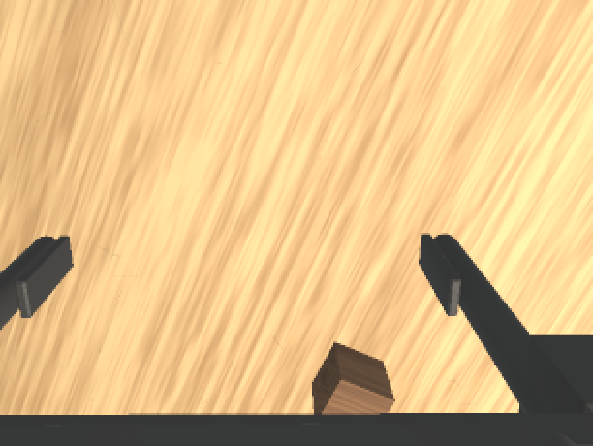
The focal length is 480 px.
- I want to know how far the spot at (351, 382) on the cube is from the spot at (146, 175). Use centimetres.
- 17.3 centimetres
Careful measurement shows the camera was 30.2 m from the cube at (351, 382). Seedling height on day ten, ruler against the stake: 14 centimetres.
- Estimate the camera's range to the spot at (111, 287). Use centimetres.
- 31.4 centimetres
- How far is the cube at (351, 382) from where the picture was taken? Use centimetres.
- I think there's been a mix-up: it looks like 30.2 centimetres, not 30.2 m.
